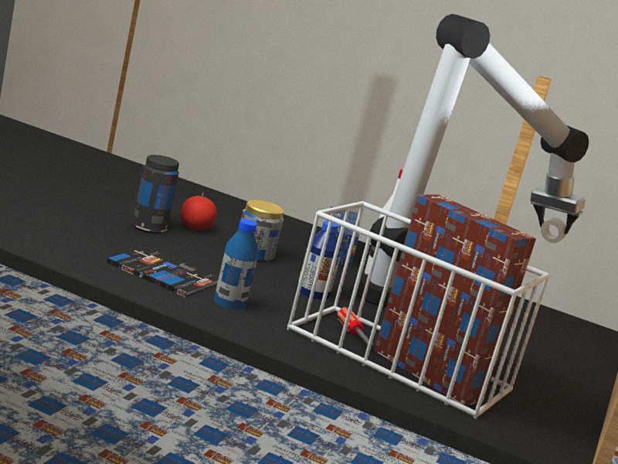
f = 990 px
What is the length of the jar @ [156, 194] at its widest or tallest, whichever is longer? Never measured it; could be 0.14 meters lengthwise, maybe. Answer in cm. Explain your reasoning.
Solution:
Distance from the camera ≈ 198.1 cm
Endpoints: (148, 232), (164, 156)
Size in the image = √((164 - 148)² + (232 - 156)²) = 78 px
Actual size = distance from the camera × size in the image / focal length = 198.1 × 78 / 990 = 15.6 cm
